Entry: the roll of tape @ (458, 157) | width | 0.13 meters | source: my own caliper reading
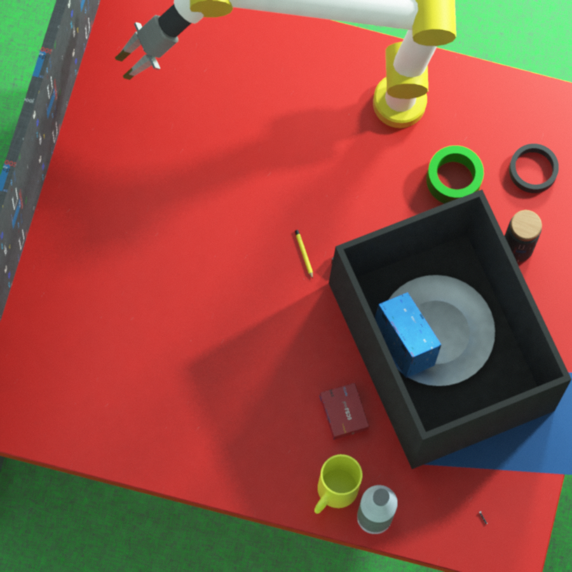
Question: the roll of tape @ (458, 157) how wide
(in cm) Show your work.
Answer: Physical size = 13.0 cm, as given
No estimate is needed, so the answer is 13.0 cm.
